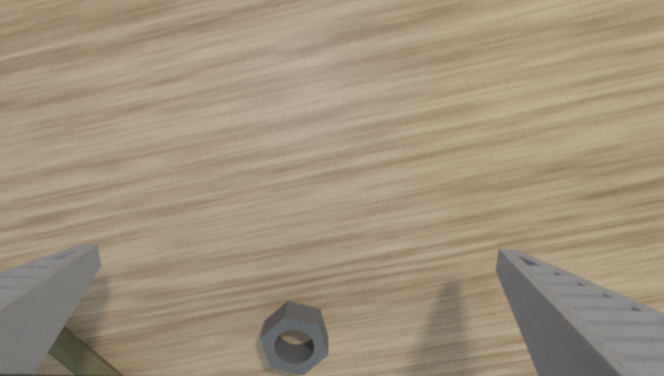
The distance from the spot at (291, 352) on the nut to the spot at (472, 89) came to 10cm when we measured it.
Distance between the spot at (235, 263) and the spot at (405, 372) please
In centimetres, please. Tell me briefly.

I get 7cm.

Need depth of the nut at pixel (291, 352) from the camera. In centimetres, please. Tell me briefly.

16.1cm.

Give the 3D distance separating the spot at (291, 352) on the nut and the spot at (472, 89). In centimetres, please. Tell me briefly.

I get 10cm.

